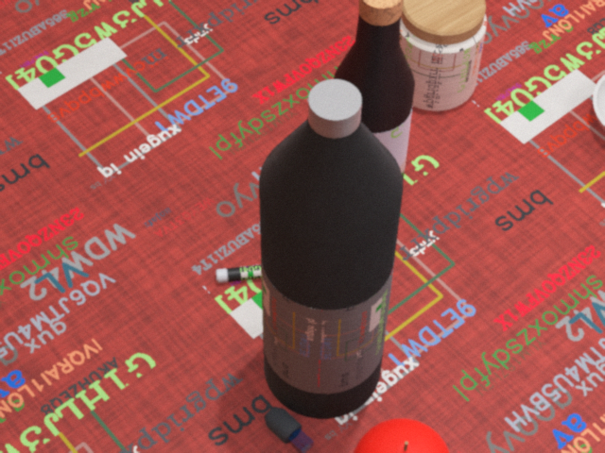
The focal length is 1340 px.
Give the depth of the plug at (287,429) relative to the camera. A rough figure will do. 38 inches
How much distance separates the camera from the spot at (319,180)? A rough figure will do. 30 inches
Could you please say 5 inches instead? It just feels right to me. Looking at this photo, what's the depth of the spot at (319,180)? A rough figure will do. 30 inches
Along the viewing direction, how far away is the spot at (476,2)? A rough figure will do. 43 inches
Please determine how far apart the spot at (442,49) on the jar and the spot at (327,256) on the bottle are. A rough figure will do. 13 inches
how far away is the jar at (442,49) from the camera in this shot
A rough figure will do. 43 inches
